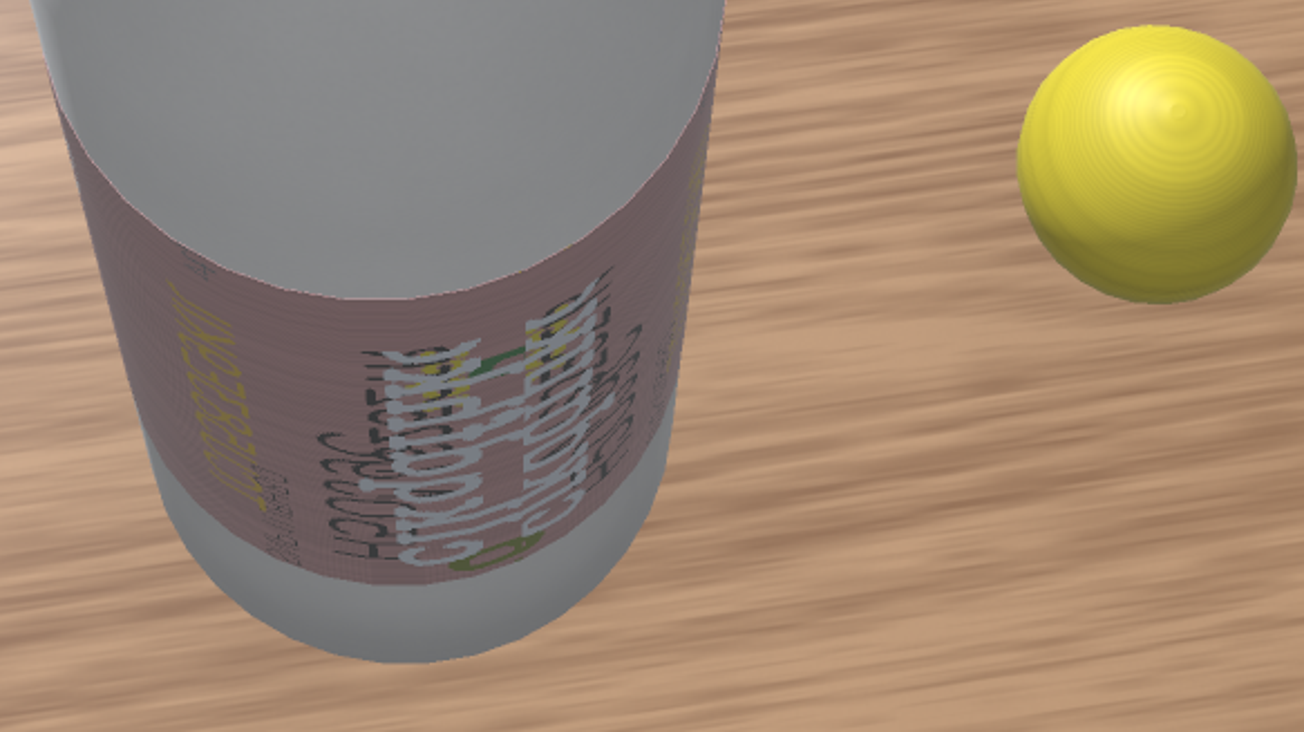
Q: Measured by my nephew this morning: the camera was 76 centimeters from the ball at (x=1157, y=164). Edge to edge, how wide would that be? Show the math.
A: Distance from the camera = 76.0 cm (as stated)
Endpoints: (1018, 164), (1296, 164)
Span in the image = 1296 − 1018 = 278 px
Focal length ≈ 3980 px
Physical span = distance from the camera × span in the image ÷ focal length = 76.0 × 278 ÷ 3980 = 5.3 cm
